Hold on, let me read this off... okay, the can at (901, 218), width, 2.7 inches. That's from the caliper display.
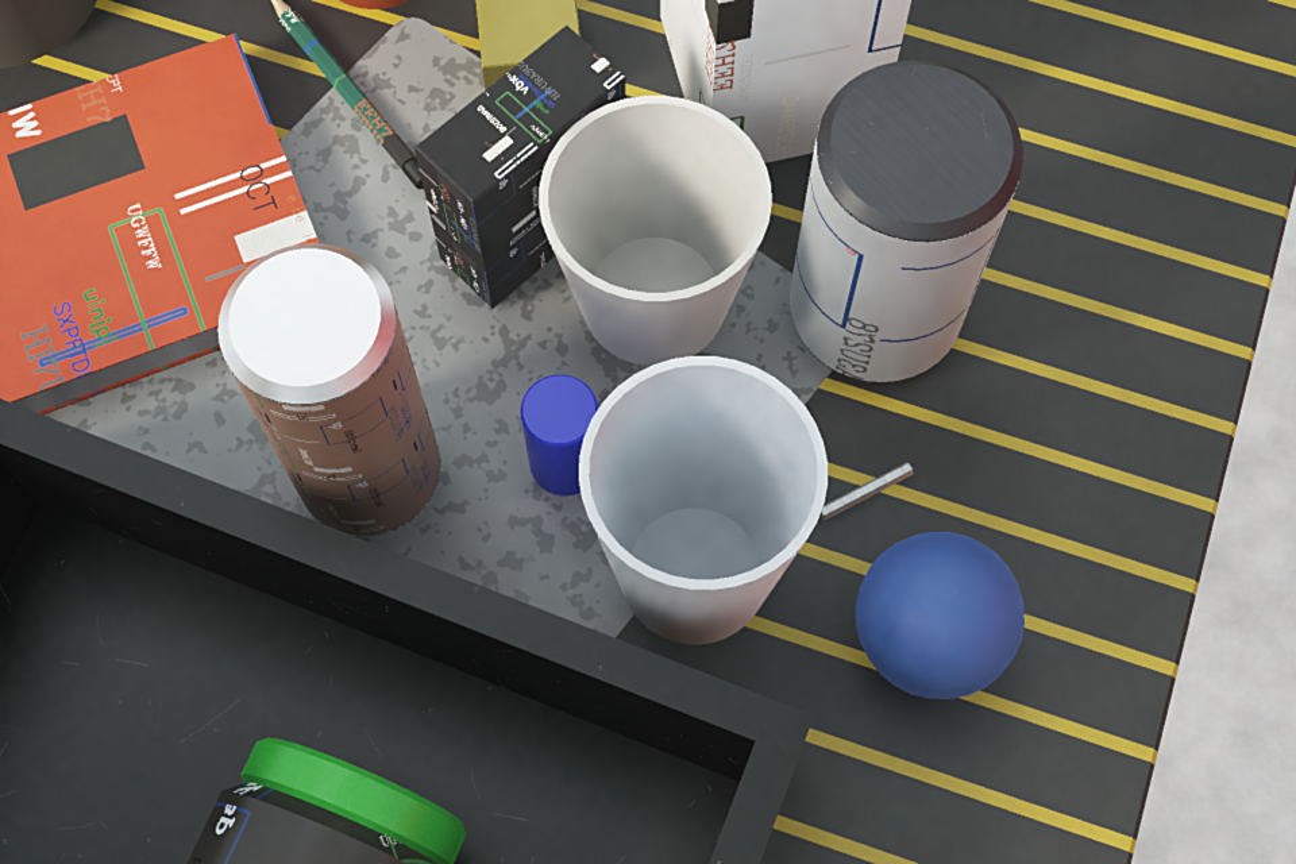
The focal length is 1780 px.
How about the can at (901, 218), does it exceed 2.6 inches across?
Yes

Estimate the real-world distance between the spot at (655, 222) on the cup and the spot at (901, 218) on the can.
6 inches

